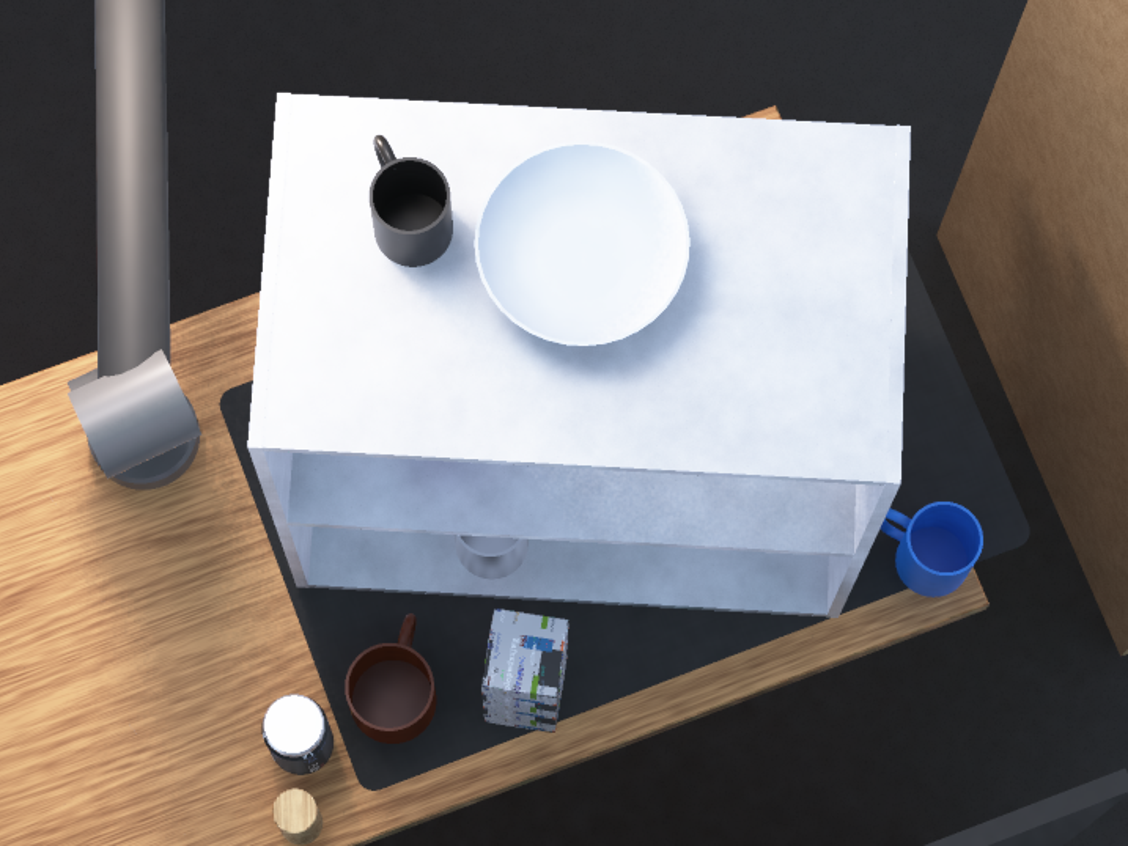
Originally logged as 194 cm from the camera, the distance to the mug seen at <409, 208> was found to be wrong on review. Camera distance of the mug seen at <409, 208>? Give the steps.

Actual size ~ 6.5 cm
Opposite edges: (370, 202), (450, 196)
Apparent size = sqrt((450 - 370)**2 + (202 - 196)**2) = 80 px
Focal length ~ 3190 px
Depth = focal length * actual size / apparent size = 3190 * 6.5 / 80 = 259.2 cm
